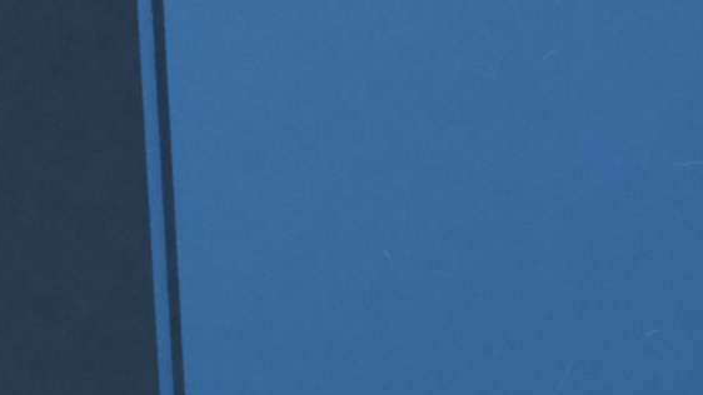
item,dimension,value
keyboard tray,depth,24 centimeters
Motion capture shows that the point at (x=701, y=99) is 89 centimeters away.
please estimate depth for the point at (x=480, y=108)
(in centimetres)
86.9 centimetres.

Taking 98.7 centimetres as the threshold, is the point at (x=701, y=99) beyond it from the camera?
No.

